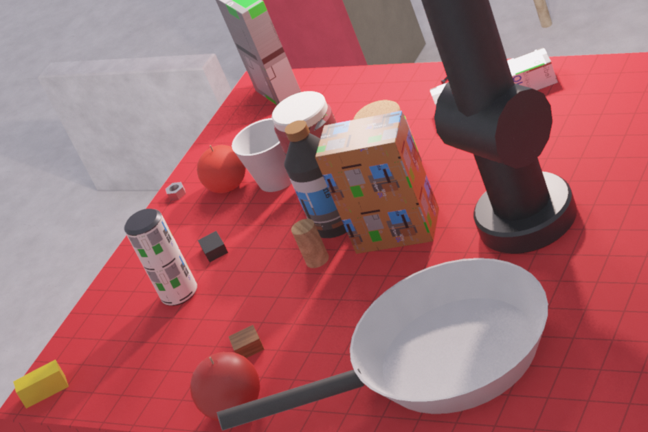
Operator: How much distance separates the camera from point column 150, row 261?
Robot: approximately 2.1 m
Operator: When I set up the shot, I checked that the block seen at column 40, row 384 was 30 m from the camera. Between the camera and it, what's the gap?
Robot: That 30 m doesn't fit this picture. I'd estimate 2.08 m.
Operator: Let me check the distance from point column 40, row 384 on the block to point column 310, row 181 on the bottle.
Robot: approximately 0.44 m
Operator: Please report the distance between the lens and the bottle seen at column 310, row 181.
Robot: approximately 2.1 m
